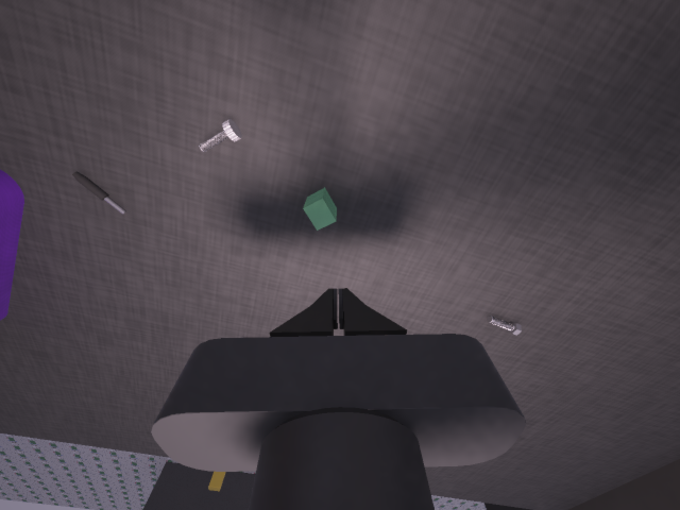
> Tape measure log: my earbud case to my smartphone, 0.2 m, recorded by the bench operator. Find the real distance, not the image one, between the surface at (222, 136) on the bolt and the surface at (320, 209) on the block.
0.09 m.
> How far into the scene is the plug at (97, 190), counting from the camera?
0.219 m.
